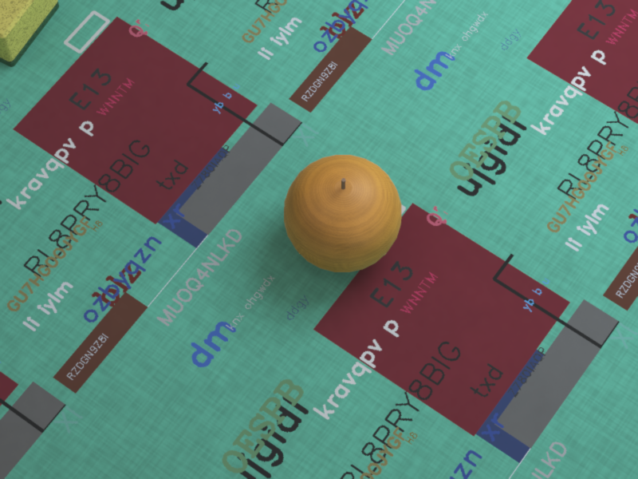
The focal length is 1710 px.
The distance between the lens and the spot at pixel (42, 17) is 116.5cm.
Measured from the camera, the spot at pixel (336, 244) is 104.2cm away.
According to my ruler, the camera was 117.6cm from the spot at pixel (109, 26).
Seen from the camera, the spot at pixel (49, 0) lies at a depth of 116.3cm.
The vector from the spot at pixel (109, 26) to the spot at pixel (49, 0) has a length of 4.4cm.
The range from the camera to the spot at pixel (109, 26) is 117.6cm.
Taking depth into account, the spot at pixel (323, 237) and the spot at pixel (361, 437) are 12.4cm apart.
